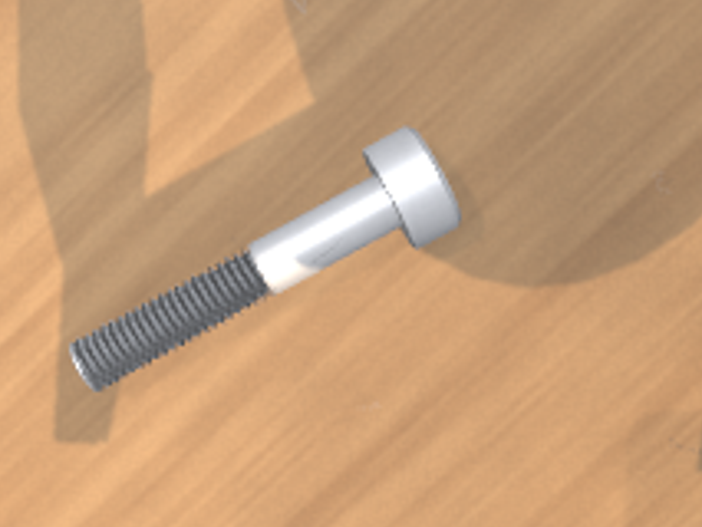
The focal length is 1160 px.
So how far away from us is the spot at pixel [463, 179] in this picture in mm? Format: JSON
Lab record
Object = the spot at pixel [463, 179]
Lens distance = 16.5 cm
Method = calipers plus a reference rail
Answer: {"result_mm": 165}
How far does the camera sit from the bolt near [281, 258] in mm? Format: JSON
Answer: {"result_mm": 153}
